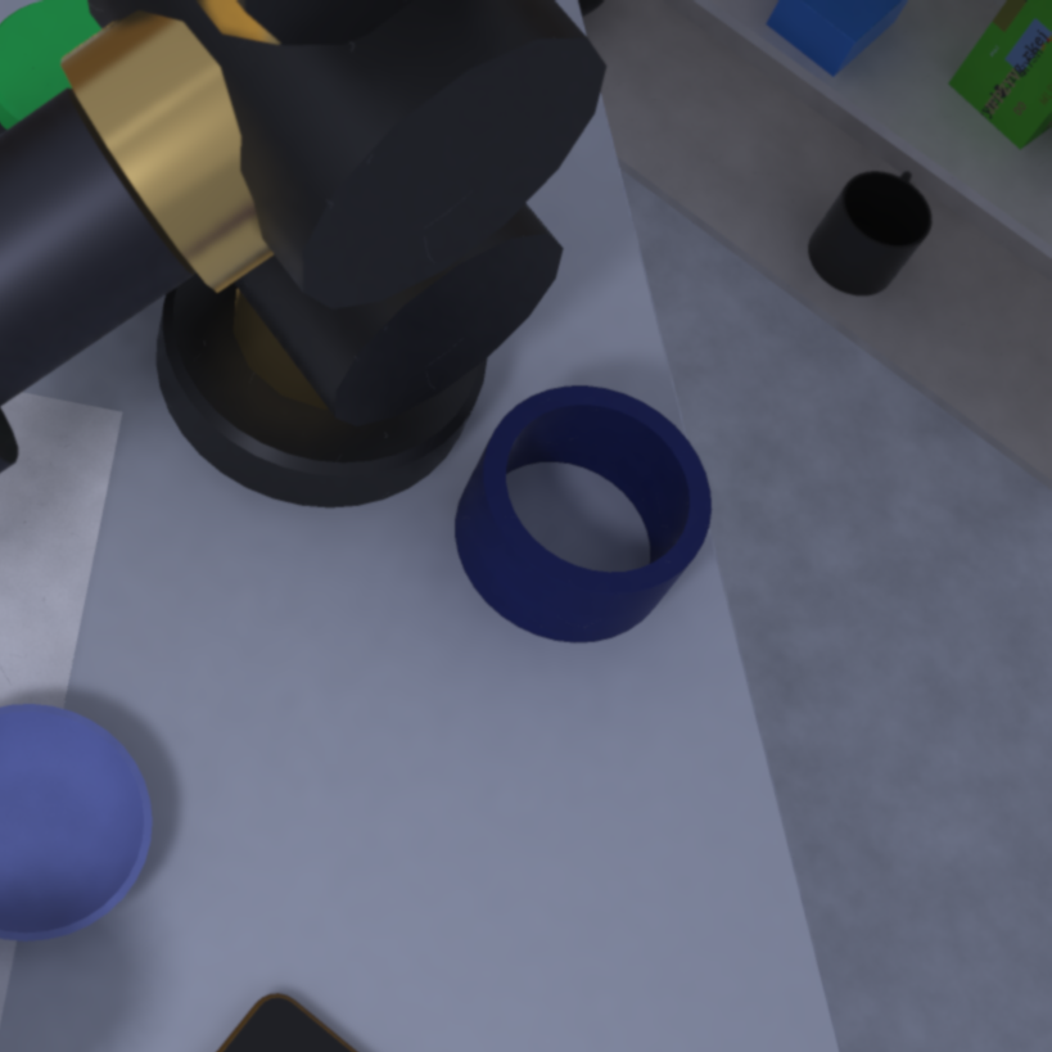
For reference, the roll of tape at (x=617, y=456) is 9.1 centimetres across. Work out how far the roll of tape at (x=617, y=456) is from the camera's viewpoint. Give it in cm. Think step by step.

Real span ≈ 9.1 cm (as stated)
Edges: (485, 450), (677, 579)
Span in the image = √((677 - 485)² + (579 - 450)²) = 231 px
Focal length ≈ 1870 px
Distance = focal length × real span / span in the image = 1870 × 9.1 / 231 = 73.7 cm
